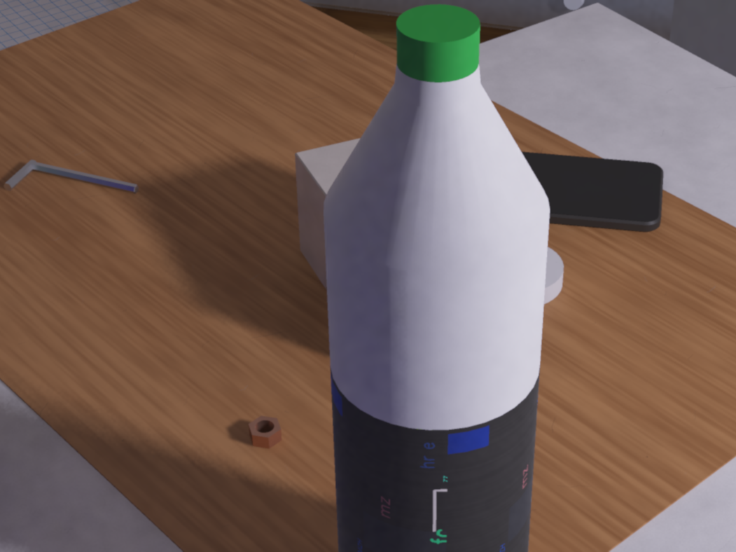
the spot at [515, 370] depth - 58.8 centimetres
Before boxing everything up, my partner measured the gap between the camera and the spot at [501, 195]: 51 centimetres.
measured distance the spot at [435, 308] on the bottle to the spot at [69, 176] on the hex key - 49.7 centimetres
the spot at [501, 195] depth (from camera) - 51 centimetres
